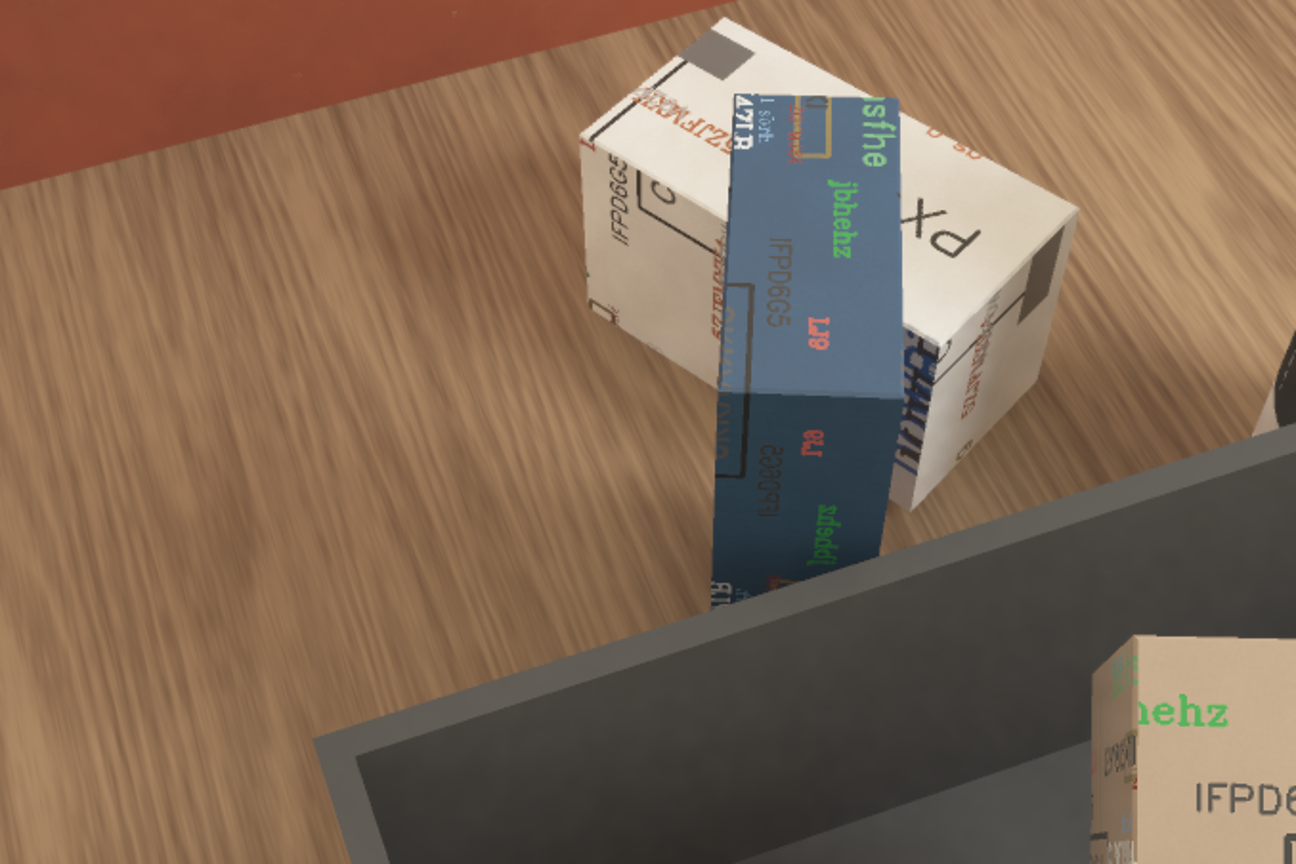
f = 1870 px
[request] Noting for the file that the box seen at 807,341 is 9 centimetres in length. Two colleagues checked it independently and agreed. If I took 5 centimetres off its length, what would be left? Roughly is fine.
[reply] 4 centimetres
